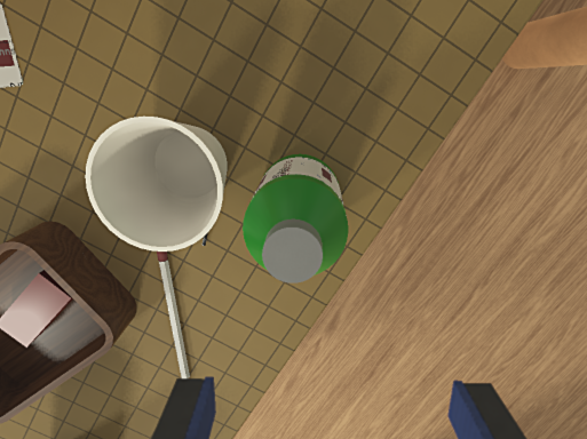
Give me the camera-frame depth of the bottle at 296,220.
0.217 meters.
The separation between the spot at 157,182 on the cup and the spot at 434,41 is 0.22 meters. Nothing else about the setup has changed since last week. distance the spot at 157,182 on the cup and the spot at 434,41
0.22 meters.
